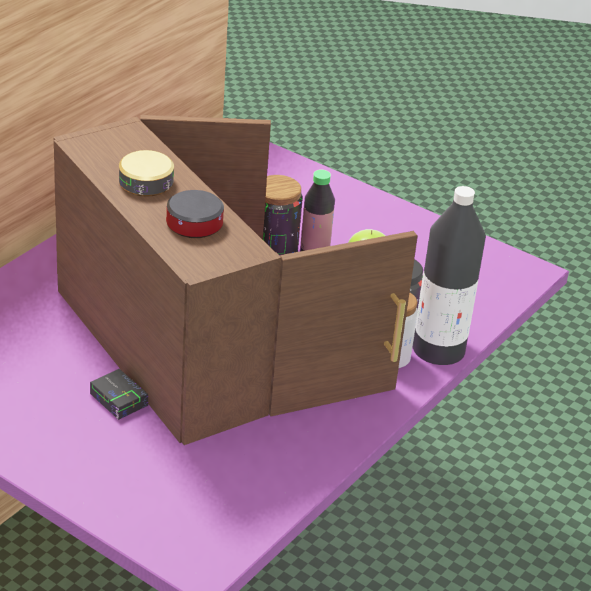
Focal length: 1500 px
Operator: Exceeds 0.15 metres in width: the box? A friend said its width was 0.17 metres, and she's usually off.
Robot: no
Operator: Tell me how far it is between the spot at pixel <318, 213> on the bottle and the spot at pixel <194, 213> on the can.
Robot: about 0.49 metres
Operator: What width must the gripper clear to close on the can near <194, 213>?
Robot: about 0.08 metres
